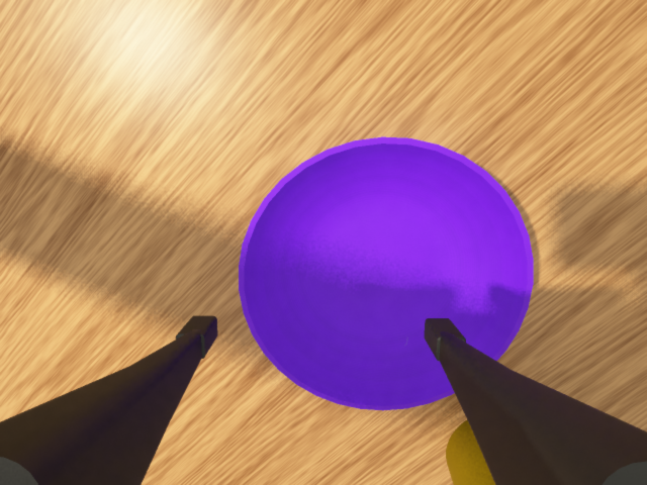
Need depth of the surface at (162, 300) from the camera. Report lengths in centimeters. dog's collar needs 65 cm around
Somewhere near 25.5 cm.
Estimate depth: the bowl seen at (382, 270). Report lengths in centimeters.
About 23.8 cm.
